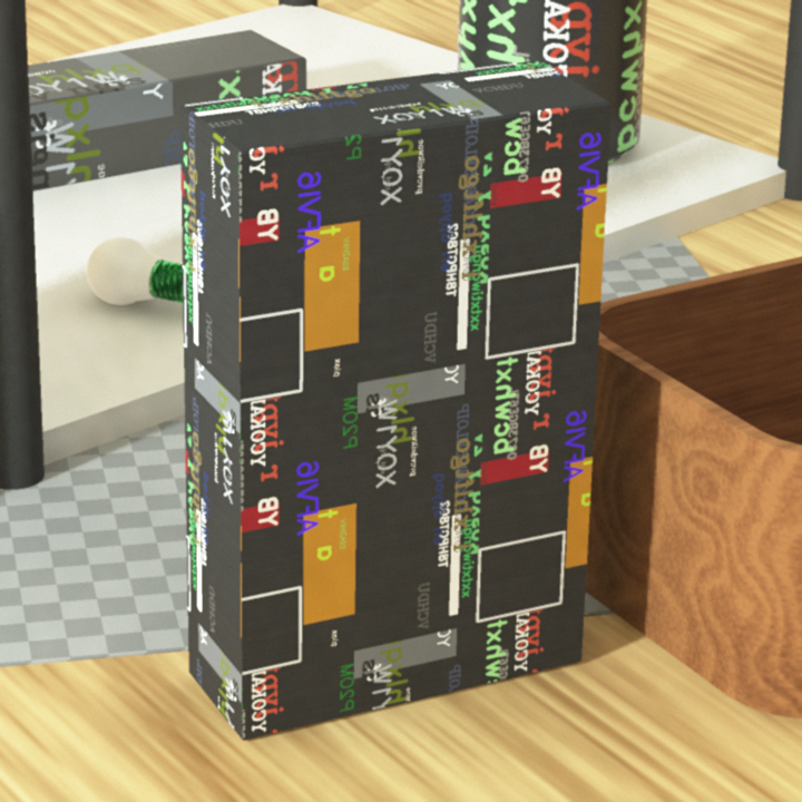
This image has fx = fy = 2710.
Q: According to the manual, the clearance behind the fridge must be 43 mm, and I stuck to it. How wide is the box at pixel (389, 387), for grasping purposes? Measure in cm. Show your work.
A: Distance ≈ 72.1 cm
Edges: (185, 403), (595, 397)
Span in the image = √((595 − 185)² + (403 − 397)²) = 410 px
True span = distance × span in the image ÷ focal length = 72.1 × 410 ÷ 2710 = 10.9 cm
